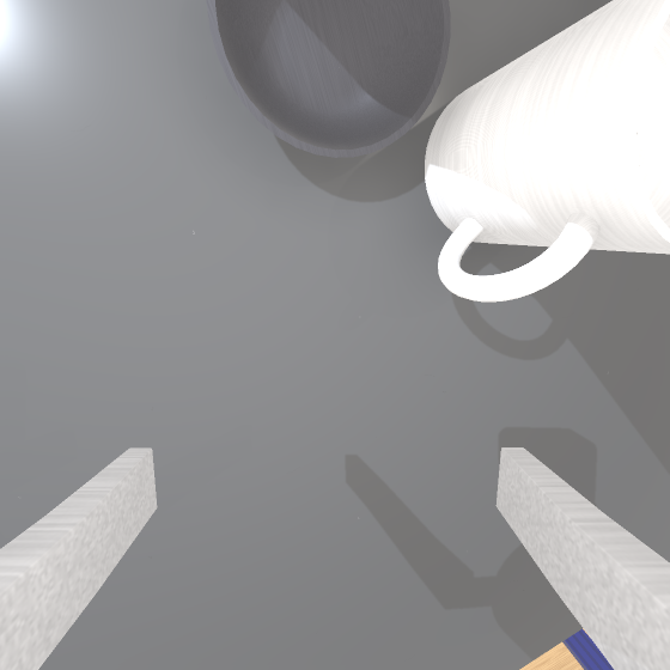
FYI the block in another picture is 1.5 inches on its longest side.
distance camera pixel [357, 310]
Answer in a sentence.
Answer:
The distance between the lens and pixel [357, 310] is 8.4 inches.
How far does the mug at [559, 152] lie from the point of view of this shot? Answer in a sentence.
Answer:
Seen from the camera, the mug at [559, 152] lies at a depth of 4.7 inches.
